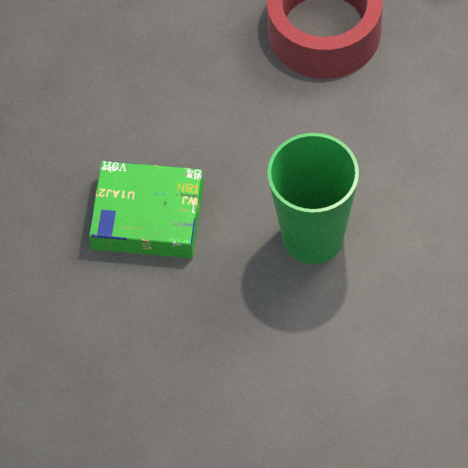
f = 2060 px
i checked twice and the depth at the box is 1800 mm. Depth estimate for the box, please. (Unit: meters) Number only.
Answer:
1.8
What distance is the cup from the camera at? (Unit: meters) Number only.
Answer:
1.79
